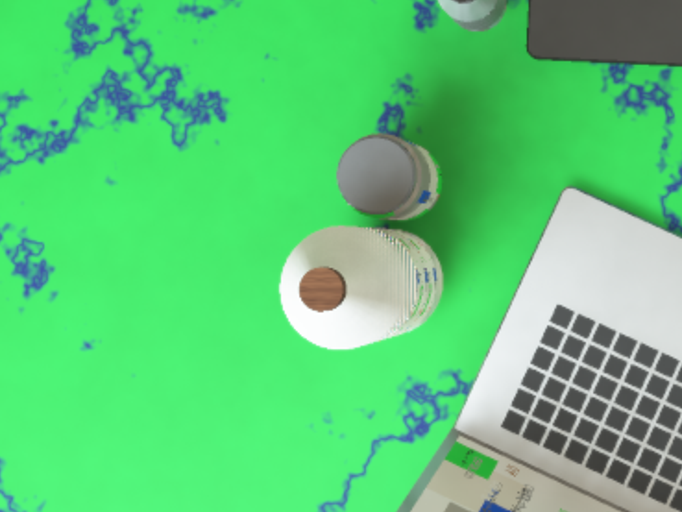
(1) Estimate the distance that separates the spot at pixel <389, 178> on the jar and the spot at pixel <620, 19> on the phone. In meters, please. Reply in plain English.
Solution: Approximately 0.26 m.
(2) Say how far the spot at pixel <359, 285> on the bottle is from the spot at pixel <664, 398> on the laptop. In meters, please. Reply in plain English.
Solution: Close to 0.35 m.
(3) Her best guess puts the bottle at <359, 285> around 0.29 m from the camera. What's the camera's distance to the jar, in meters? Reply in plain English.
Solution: Around 1.45 m.
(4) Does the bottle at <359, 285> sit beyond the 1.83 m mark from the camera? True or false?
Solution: false
